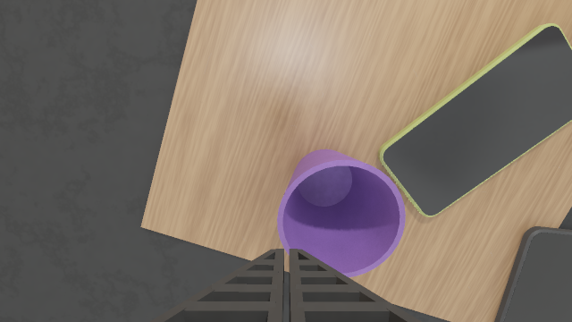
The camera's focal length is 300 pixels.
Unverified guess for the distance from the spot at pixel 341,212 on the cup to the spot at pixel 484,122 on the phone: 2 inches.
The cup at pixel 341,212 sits 8.7 inches from the camera.
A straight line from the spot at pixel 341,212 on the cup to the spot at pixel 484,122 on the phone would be 4.7 inches long.
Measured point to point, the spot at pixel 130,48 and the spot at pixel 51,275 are 7.9 inches apart.
